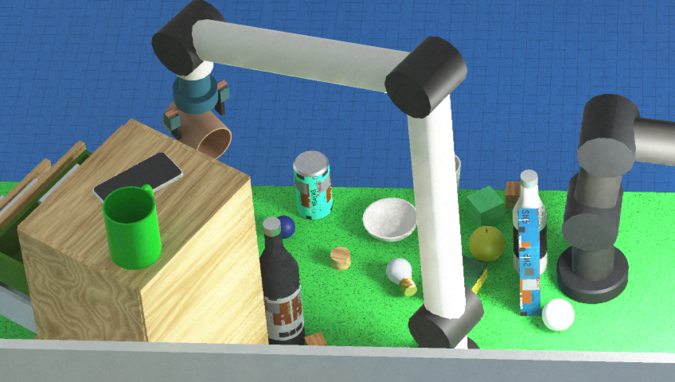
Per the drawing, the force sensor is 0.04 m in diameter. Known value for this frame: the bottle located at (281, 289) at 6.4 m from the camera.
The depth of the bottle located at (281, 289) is 6.4 m.
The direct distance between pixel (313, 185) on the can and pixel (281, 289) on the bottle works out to 0.4 m.
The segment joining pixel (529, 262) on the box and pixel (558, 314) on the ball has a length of 0.14 m.
